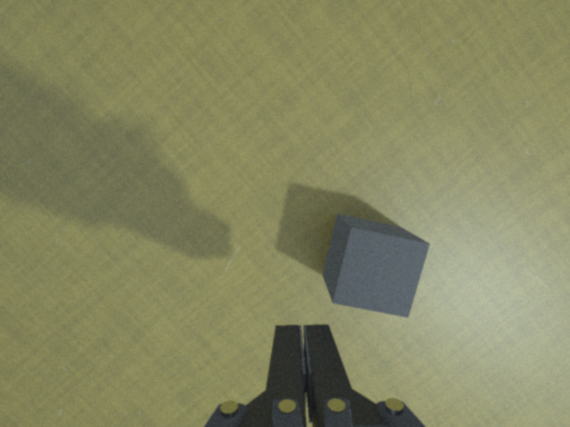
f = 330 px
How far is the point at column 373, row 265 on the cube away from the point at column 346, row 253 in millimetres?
~15 millimeters.
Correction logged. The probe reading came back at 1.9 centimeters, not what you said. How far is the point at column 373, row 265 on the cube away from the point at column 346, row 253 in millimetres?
19 millimeters.
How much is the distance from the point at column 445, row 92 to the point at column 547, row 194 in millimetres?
~110 millimeters.
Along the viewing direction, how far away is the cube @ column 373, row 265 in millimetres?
~205 millimeters.
